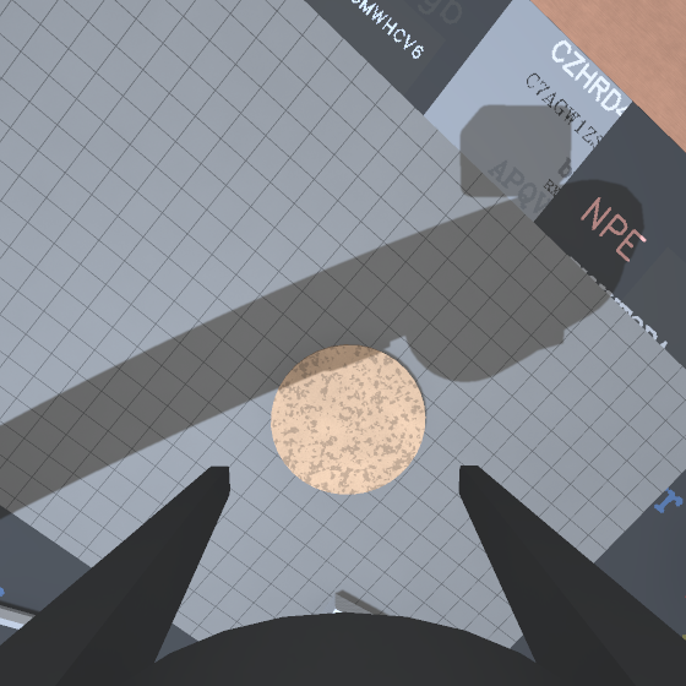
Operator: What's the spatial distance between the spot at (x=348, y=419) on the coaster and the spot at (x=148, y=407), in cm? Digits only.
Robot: 11.3
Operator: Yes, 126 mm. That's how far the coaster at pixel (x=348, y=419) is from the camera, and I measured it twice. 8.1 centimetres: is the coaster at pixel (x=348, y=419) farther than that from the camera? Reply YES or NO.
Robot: YES
